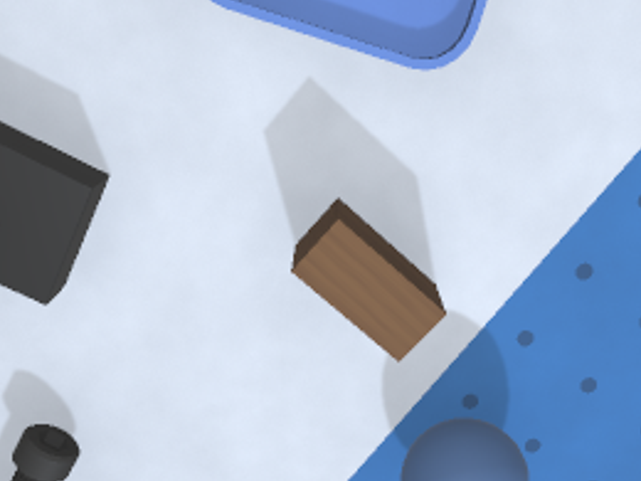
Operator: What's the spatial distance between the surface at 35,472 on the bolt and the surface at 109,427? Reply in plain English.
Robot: Around 45 mm.
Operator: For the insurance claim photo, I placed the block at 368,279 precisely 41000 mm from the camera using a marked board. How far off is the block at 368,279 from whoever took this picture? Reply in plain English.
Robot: That 41000 mm doesn't fit this picture. I'd estimate 393 mm.
